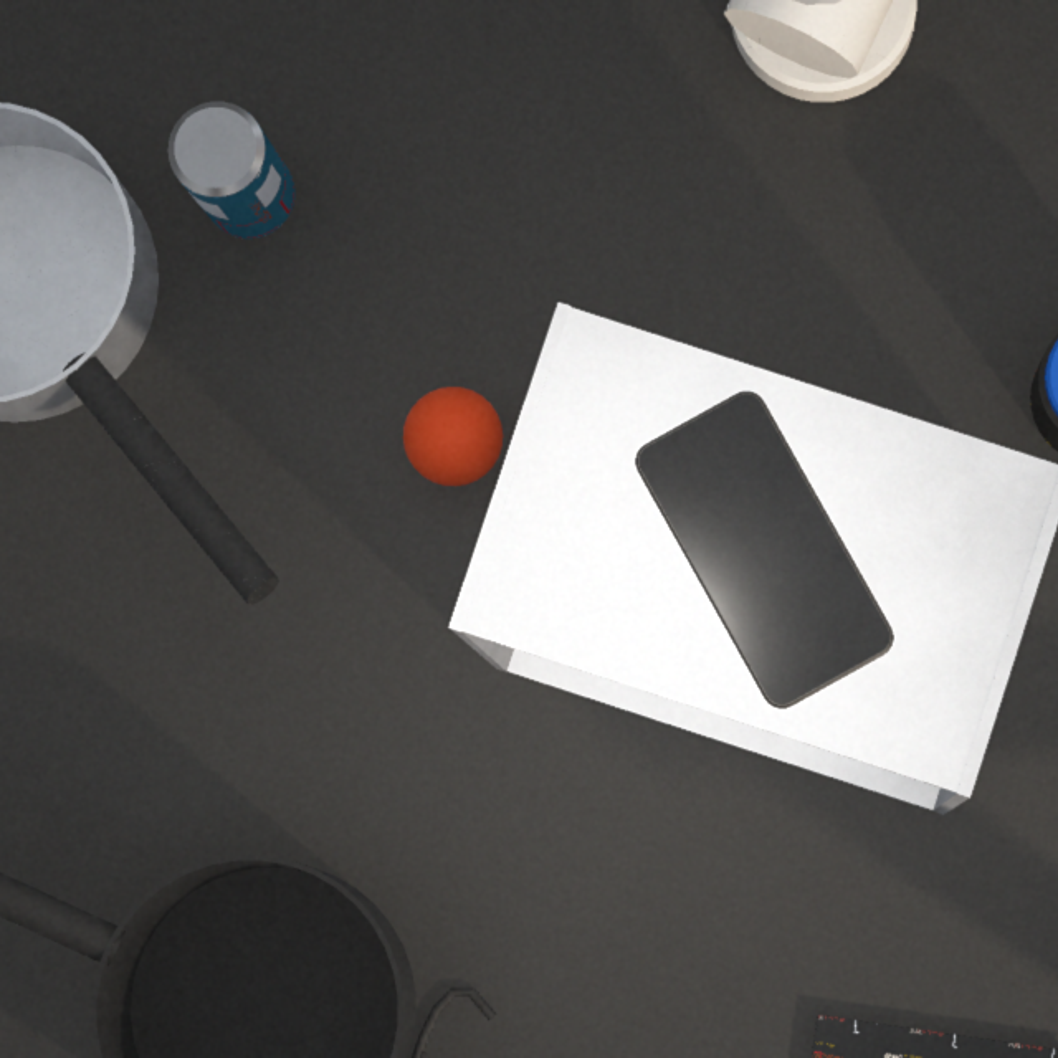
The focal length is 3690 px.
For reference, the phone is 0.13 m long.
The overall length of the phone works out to 0.13 m.
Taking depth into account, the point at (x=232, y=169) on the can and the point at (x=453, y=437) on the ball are 0.17 m apart.
